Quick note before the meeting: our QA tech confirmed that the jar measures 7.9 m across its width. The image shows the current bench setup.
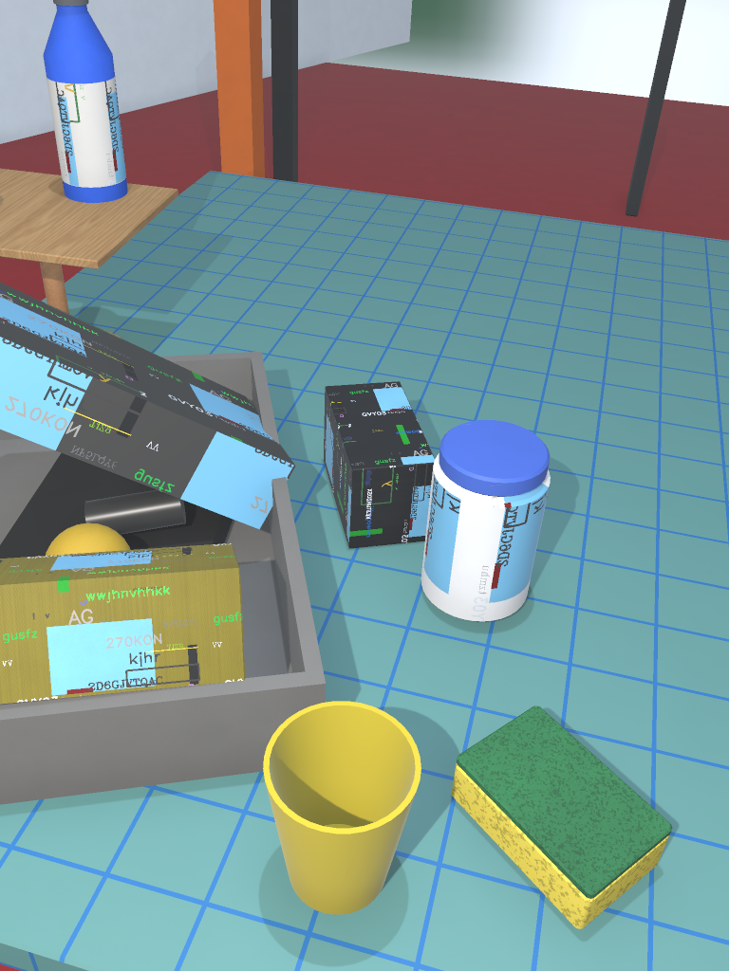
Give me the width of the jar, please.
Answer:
7.9 m can't be right. It looks like about 7.9 centimeters.
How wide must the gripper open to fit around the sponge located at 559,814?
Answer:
7.7 centimeters
